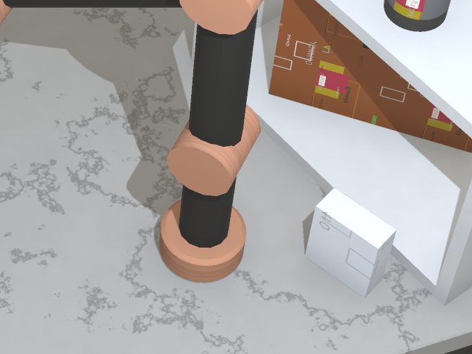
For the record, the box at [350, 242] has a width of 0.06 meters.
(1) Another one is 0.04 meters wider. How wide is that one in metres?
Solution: 0.1 meters
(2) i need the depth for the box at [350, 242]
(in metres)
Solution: about 1.11 meters
